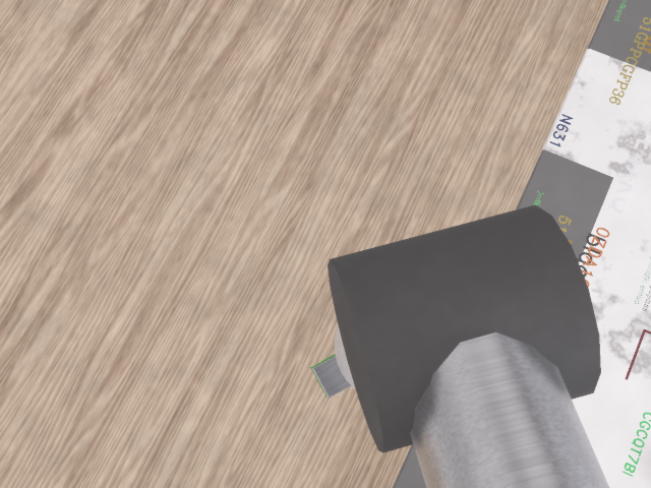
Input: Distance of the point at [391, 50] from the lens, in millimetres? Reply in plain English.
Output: About 2076 mm.
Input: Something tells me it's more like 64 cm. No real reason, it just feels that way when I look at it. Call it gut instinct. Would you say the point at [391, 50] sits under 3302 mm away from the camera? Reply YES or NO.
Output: YES.
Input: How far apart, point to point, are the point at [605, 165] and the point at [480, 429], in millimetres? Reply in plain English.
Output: Looks like 672 mm.
